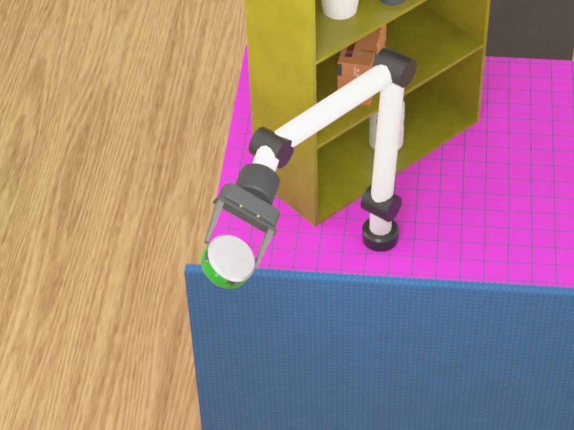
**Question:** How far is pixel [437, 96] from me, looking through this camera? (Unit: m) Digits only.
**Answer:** 3.22

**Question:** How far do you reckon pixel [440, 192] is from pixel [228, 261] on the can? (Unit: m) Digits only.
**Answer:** 0.74

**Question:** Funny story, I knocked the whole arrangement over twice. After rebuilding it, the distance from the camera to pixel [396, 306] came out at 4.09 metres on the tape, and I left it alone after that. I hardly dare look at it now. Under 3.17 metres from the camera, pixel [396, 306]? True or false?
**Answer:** false

